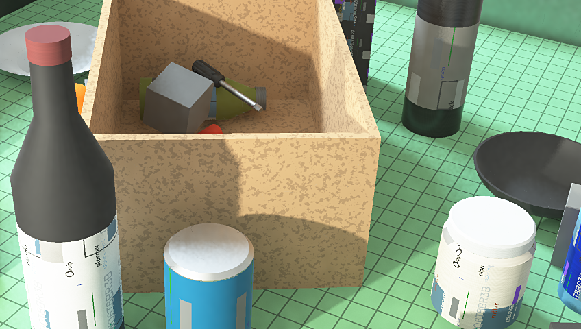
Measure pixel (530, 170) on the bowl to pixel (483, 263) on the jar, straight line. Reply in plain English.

approx 31.2 centimetres

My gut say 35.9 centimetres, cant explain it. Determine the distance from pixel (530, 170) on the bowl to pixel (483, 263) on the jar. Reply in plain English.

They're about 31.2 centimetres apart.

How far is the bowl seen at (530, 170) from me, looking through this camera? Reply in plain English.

I'd say 103.7 centimetres.

